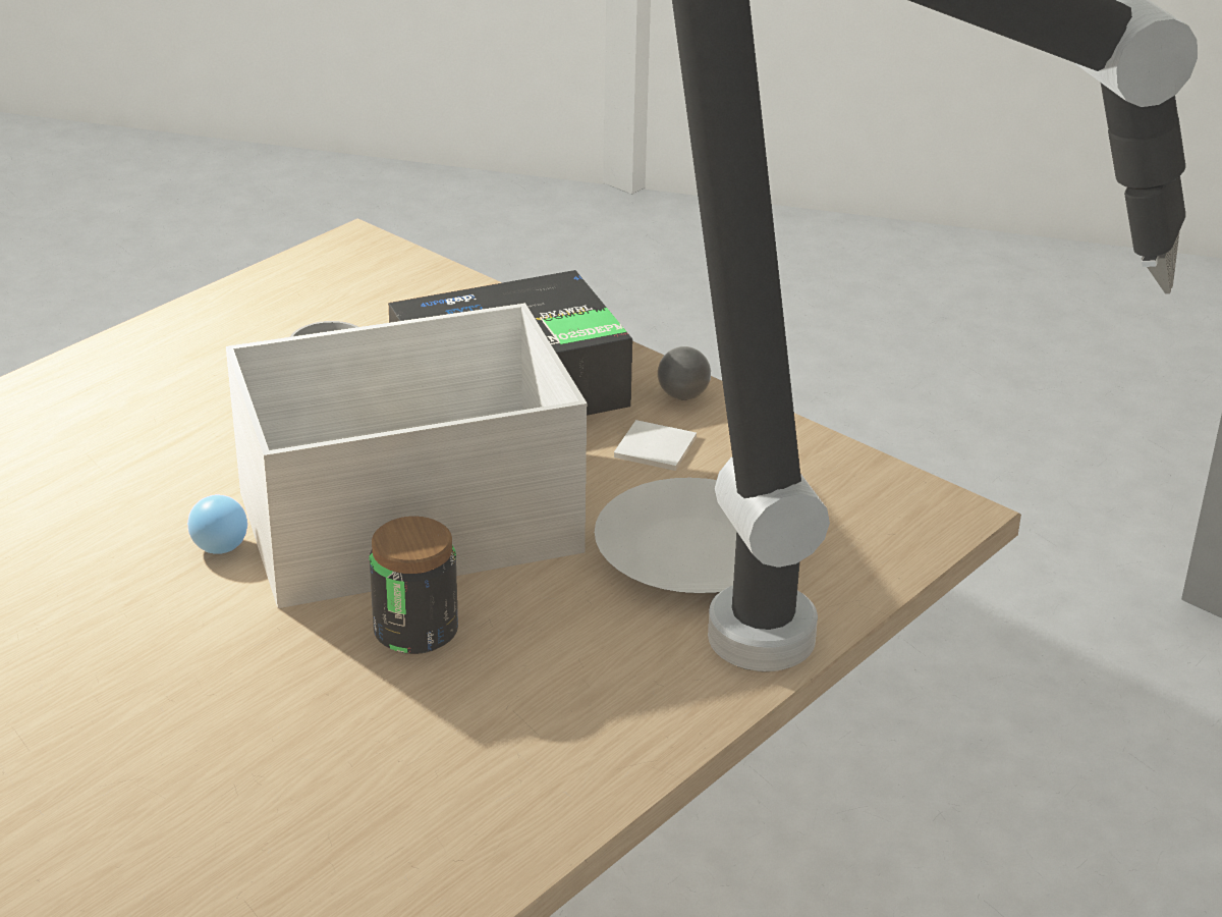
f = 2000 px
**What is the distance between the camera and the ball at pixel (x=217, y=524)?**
approx. 1.9 meters

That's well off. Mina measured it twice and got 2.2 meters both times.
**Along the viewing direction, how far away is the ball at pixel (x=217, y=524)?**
2.2 meters

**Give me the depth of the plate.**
approx. 2.28 meters

